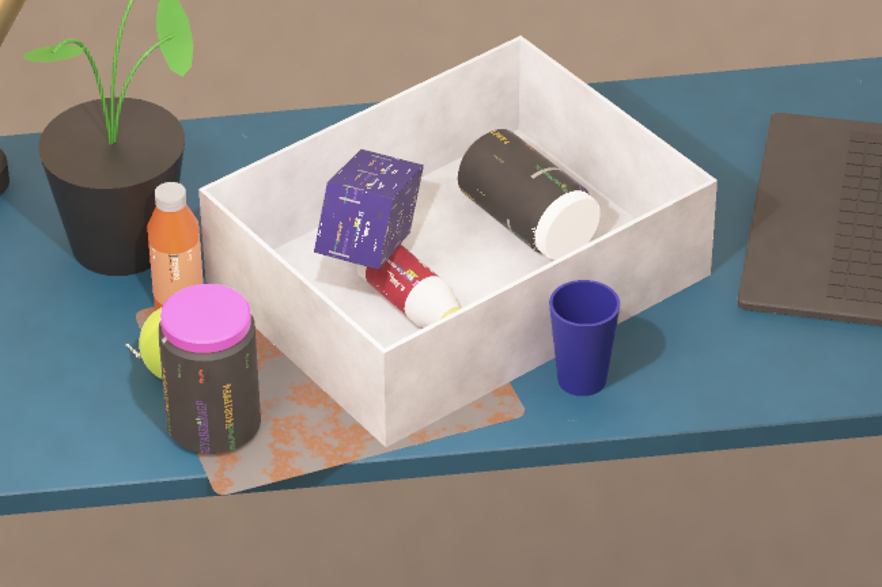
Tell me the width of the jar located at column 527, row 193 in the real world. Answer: 0.08 m
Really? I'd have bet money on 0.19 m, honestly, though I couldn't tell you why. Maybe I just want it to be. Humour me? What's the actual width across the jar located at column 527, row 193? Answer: 0.08 m
